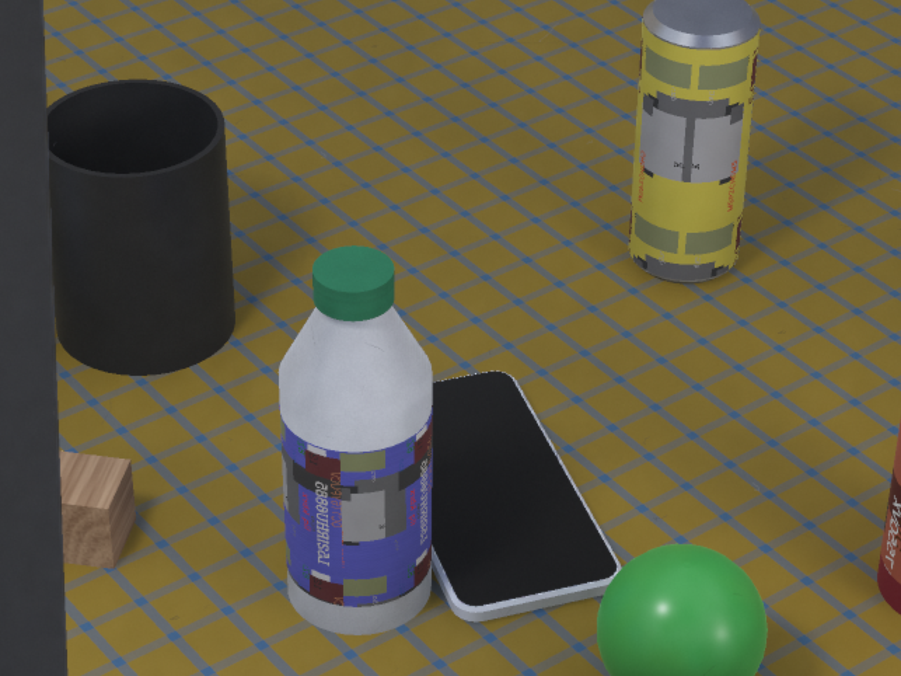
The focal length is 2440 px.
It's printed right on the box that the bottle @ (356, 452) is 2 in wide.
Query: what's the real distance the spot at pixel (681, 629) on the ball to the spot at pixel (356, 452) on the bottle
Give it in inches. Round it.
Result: approx. 5 in
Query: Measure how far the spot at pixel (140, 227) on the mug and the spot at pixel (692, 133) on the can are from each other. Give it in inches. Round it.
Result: approx. 9 in
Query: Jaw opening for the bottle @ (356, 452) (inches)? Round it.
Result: 2 in
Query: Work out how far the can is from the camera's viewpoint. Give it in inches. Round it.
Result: approx. 40 in
